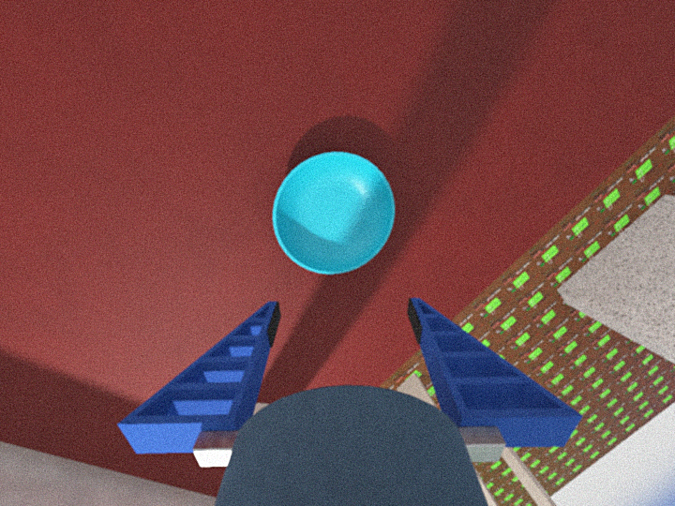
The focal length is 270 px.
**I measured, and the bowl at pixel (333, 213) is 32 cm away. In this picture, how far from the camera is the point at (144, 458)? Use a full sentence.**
The depth of the point at (144, 458) is 40 cm.

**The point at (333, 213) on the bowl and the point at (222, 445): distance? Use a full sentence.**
From the point at (333, 213) on the bowl to the point at (222, 445) it is 26.1 cm.

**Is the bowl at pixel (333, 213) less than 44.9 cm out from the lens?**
yes

